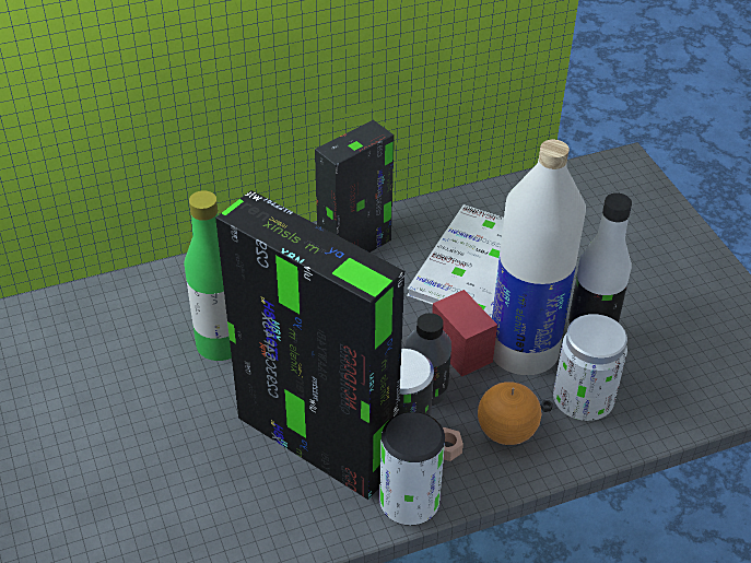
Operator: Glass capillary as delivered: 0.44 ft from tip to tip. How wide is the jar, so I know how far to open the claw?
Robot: 0.2 ft
